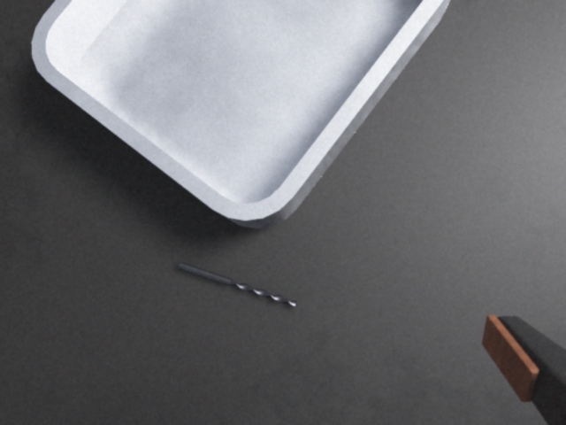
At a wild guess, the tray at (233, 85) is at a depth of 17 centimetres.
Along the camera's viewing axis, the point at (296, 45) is 21 centimetres out.
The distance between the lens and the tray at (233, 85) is 21 centimetres.
